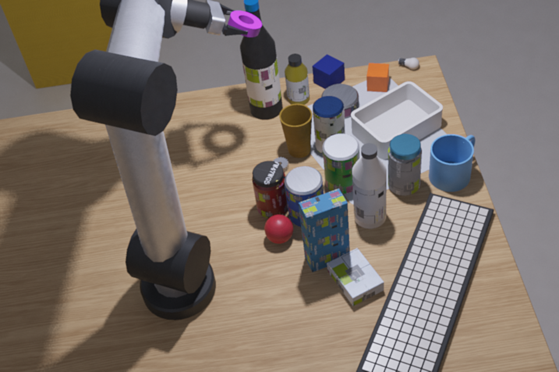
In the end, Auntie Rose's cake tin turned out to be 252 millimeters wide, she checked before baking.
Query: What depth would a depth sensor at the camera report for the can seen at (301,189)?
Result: 1549 millimeters
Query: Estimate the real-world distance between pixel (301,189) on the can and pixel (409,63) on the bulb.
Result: 523 millimeters
